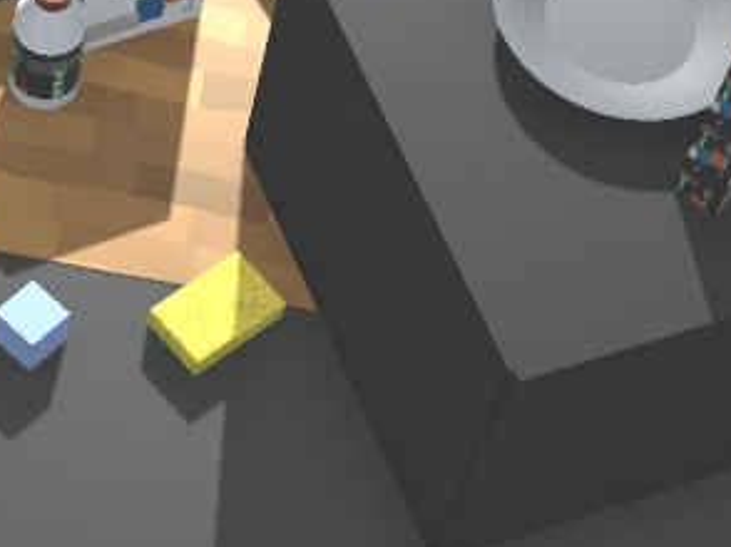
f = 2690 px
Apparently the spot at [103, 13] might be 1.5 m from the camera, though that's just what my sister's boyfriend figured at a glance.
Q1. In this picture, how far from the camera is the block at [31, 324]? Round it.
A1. 2.1 m

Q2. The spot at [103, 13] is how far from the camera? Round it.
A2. 2.2 m

